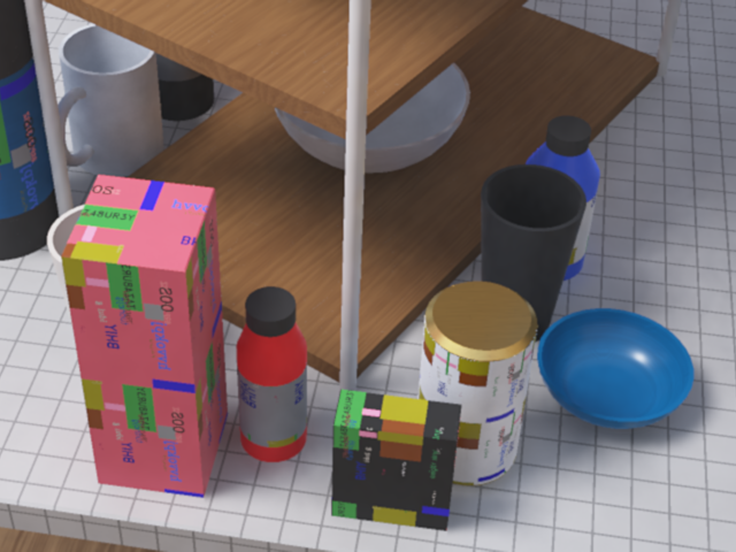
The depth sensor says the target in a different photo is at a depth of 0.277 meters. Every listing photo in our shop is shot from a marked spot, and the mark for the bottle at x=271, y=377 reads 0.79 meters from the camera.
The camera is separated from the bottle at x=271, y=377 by 0.79 meters.
